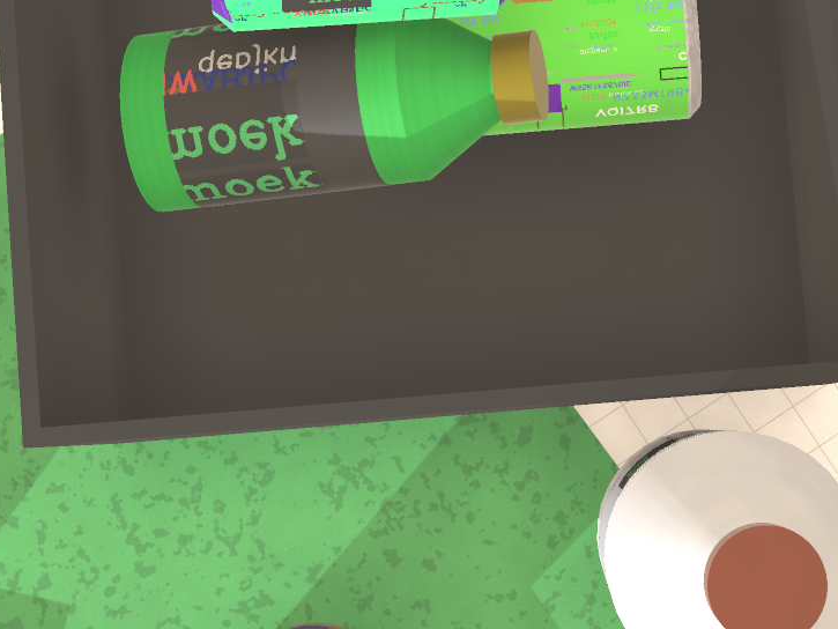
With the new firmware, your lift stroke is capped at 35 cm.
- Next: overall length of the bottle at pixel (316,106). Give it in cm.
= 13.9
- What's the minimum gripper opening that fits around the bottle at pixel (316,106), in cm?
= 5.4
